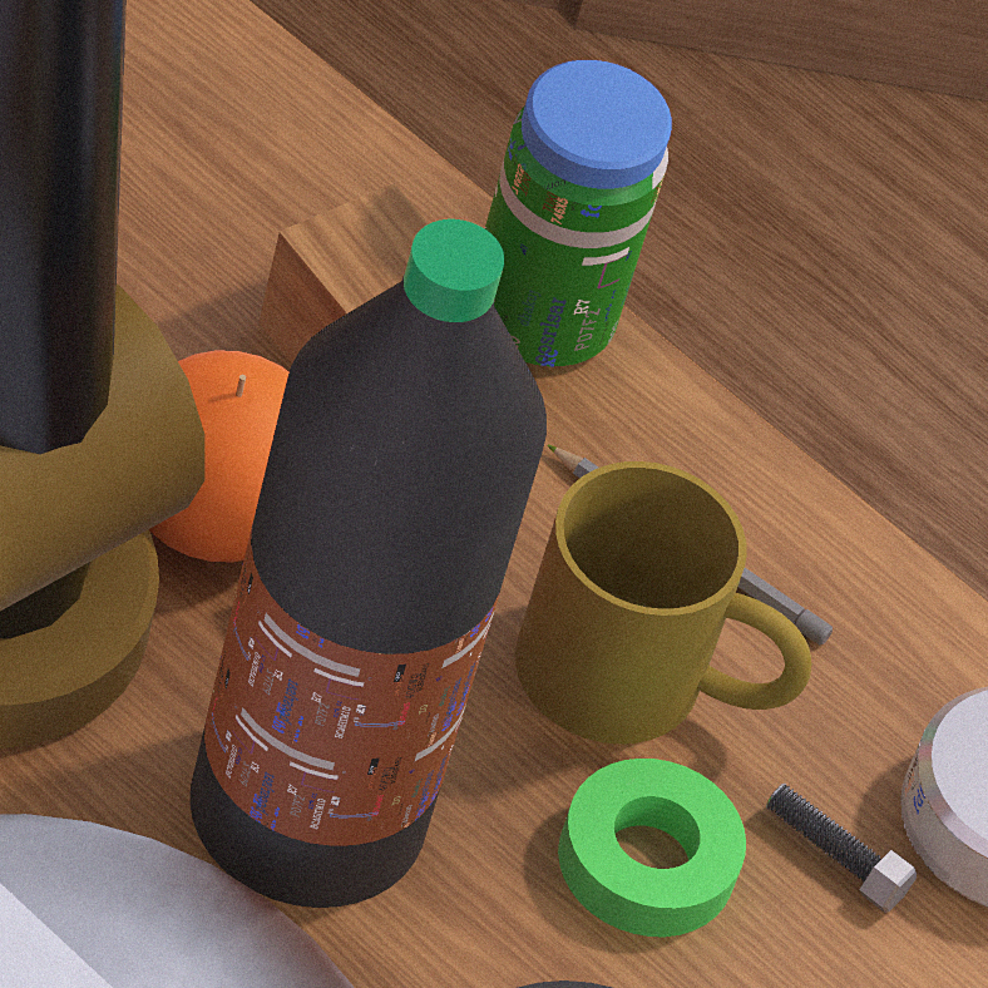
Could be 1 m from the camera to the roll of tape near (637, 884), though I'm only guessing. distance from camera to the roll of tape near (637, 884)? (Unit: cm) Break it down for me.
Physical span ≈ 6.5 cm
Opposite edges: (566, 819), (737, 876)
Apparent span = √((737 − 566)² + (876 − 819)²) = 180 px
Focal length ≈ 5170 px
Distance from the camera = focal length × physical span ÷ apparent span = 5170 × 6.5 ÷ 180 = 186.7 cm
